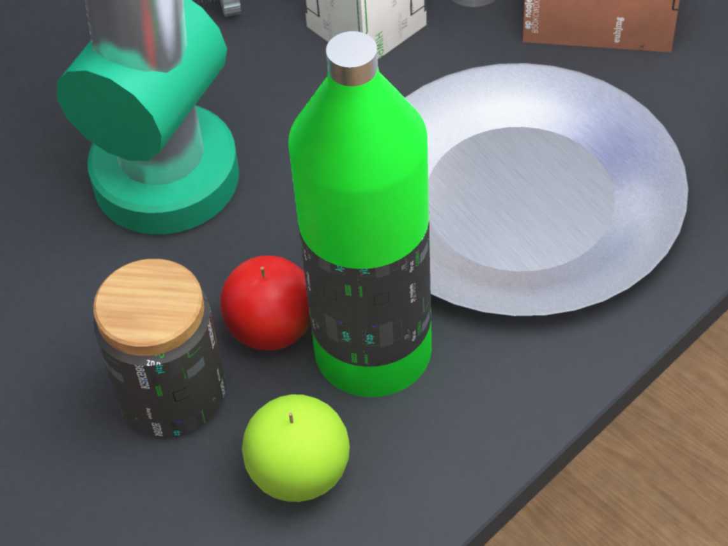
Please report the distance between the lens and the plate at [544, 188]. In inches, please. 48.8 inches
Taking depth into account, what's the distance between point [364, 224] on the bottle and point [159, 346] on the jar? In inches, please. 6.6 inches
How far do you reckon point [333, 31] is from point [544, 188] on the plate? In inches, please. 9.6 inches
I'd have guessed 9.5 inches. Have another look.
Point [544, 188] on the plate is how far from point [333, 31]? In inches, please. 9.6 inches
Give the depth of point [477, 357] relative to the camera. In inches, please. 45.2 inches
